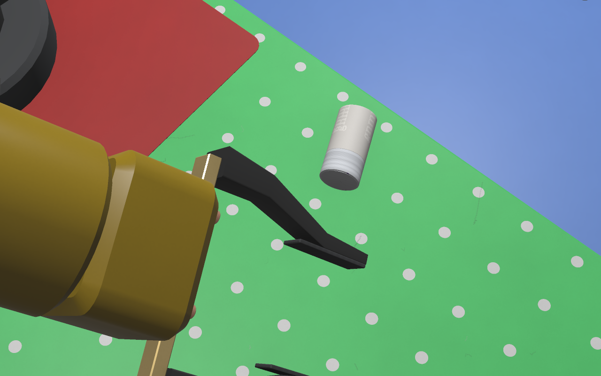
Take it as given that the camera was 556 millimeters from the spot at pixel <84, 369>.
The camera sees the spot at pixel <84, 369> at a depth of 556 millimeters.
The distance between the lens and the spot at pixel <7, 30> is 623 millimeters.
